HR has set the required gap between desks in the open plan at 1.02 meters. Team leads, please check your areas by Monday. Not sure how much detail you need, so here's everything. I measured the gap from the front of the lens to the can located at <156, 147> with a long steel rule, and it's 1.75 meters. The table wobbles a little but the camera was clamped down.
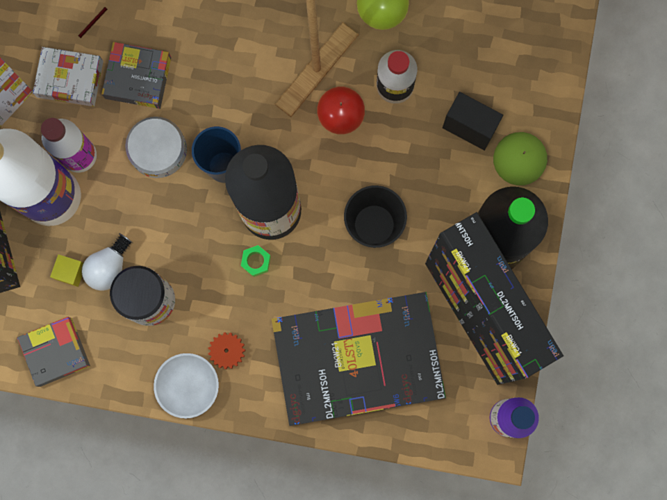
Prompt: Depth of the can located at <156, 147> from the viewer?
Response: 1.75 meters

